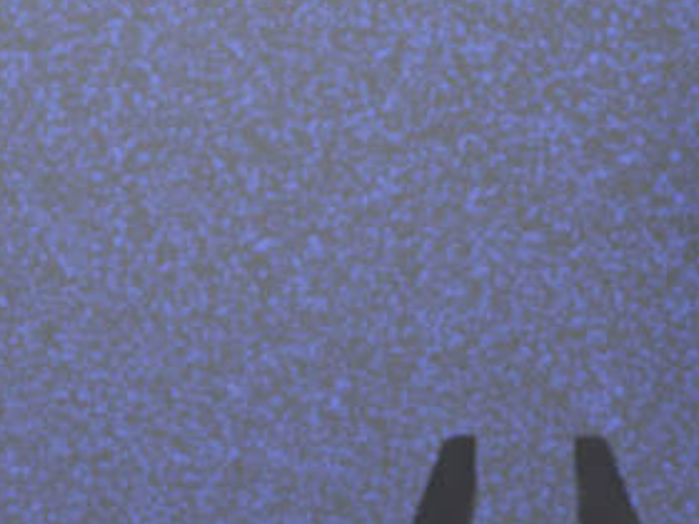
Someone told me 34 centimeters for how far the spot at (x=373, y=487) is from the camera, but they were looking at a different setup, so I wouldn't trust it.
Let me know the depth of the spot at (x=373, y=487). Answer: Roughly 30 centimeters
